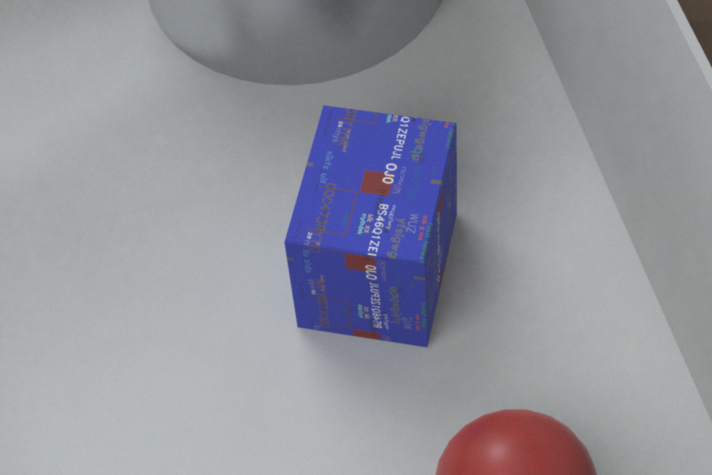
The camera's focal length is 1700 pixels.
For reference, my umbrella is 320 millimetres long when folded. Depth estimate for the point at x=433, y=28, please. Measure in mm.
Somewhere near 890 millimetres.

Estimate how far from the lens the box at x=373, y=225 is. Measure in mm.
I'd say 733 millimetres.

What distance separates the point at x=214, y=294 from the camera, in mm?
I'd estimate 802 millimetres.

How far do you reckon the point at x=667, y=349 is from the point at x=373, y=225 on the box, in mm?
Estimated: 150 millimetres.

